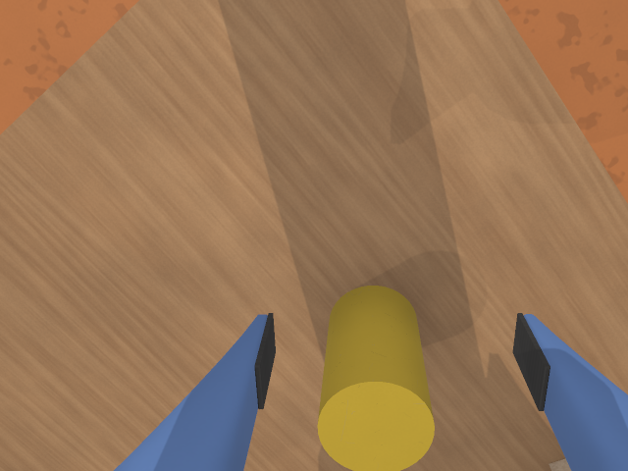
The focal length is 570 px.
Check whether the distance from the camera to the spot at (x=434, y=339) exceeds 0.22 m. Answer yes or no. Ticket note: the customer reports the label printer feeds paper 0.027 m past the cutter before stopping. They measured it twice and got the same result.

yes

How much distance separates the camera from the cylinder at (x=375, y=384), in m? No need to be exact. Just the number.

0.19

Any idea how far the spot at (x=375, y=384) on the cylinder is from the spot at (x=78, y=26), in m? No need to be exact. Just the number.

0.17

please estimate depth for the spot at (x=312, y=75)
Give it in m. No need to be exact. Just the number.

0.22

